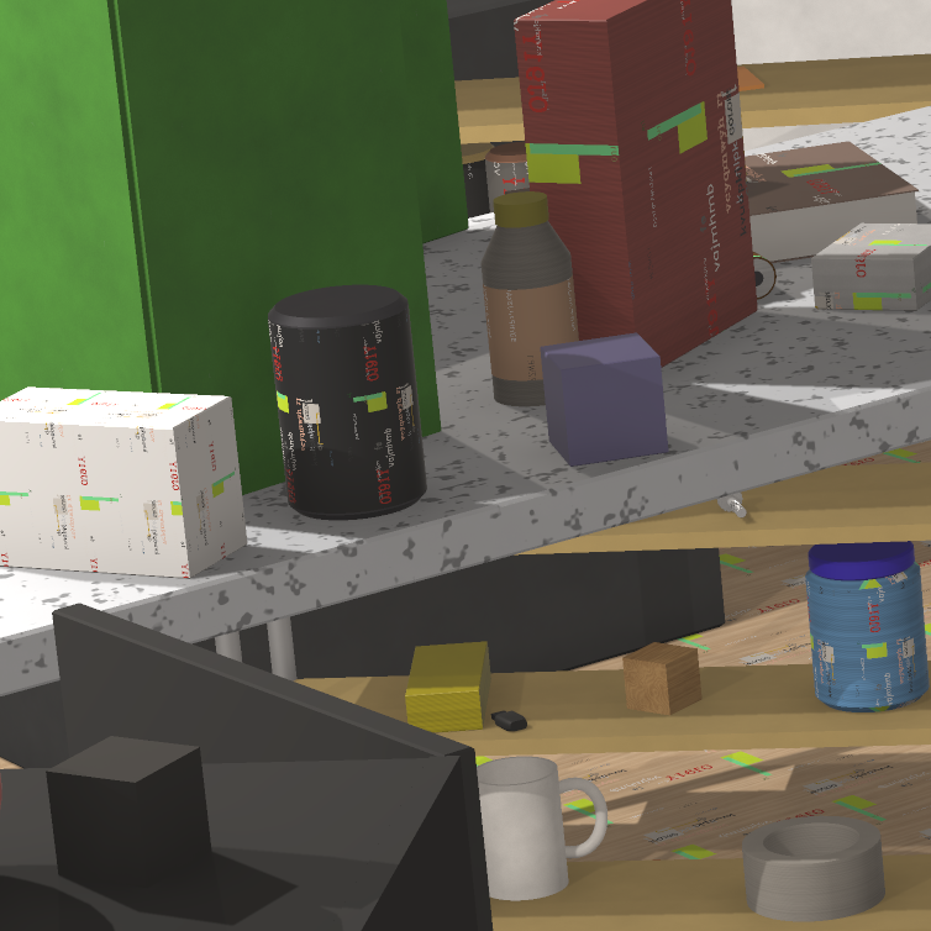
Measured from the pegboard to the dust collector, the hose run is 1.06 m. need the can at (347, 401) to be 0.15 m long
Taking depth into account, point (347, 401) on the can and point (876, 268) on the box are 0.45 m apart.
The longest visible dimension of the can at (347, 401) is 0.12 m.
